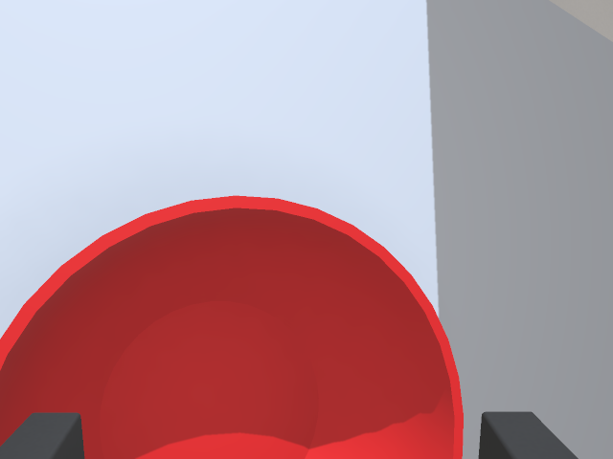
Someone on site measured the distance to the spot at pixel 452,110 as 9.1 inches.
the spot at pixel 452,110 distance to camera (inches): 9.1
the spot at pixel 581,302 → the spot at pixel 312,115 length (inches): 5.9
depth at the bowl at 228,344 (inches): 7.5
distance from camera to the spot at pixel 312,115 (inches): 8.2
